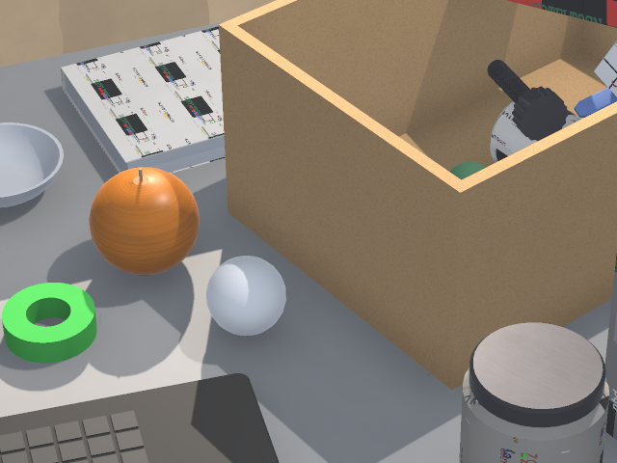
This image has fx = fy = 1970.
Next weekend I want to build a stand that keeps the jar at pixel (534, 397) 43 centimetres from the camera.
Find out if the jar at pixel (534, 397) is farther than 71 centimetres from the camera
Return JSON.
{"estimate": true}

